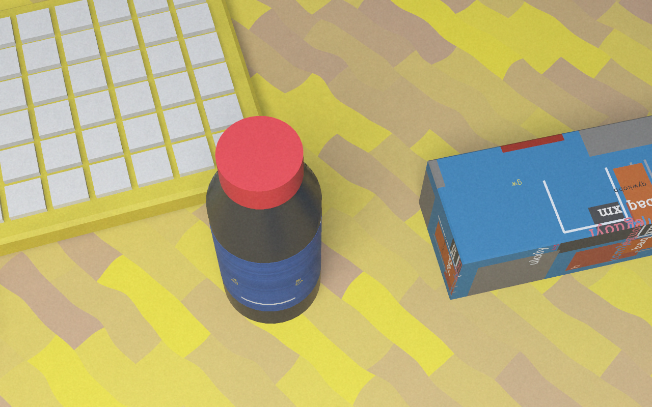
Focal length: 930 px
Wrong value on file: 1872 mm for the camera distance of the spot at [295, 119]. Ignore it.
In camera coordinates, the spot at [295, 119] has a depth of 451 mm.
